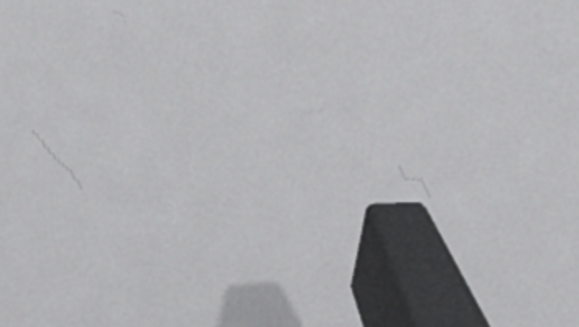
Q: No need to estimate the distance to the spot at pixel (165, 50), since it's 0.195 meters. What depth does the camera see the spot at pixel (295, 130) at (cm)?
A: 19.3 centimetres
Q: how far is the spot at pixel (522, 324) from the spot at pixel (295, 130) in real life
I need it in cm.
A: 6.9 centimetres
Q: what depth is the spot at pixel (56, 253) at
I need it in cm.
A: 19.3 centimetres
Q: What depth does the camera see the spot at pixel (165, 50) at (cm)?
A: 19.5 centimetres
